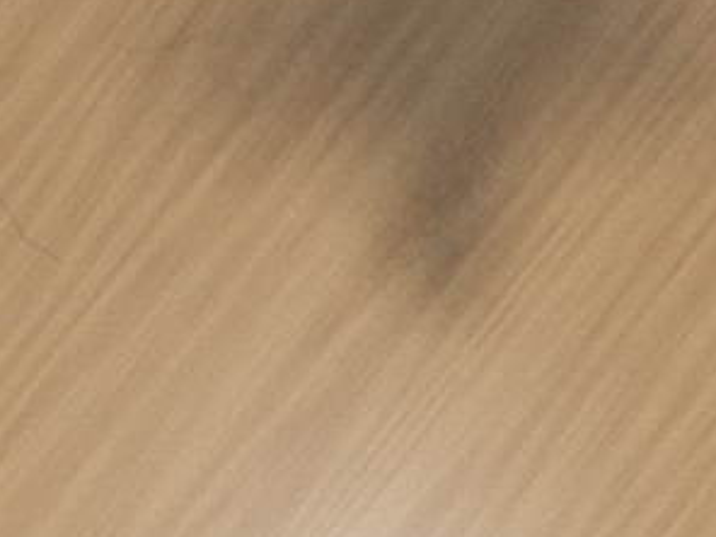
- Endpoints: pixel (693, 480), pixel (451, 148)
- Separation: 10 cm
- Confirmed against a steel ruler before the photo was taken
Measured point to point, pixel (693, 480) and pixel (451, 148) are 10 cm apart.
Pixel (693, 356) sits 26.1 cm from the camera.
